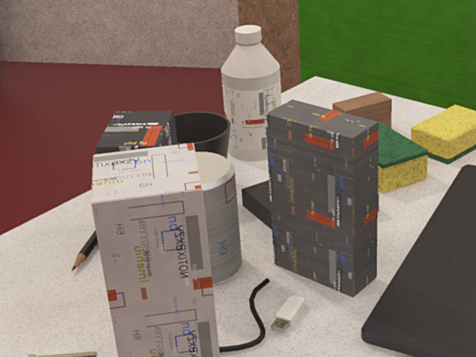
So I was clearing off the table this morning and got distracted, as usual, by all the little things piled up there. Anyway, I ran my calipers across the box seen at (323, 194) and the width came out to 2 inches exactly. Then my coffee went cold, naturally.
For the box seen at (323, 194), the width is 2 inches.
